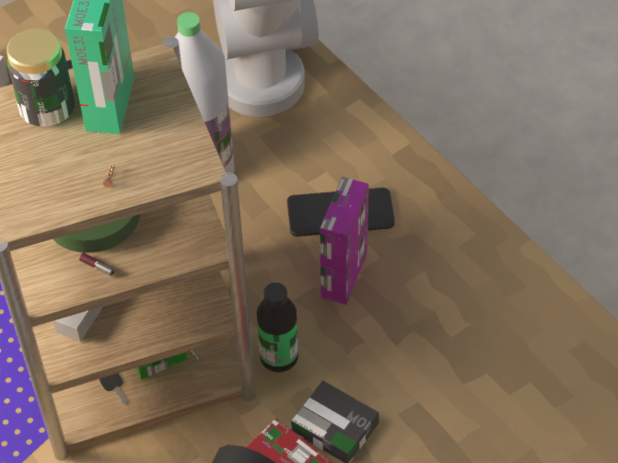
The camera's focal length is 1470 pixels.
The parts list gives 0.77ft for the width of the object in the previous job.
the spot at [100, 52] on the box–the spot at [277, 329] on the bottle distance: 1.7ft
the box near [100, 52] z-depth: 5ft
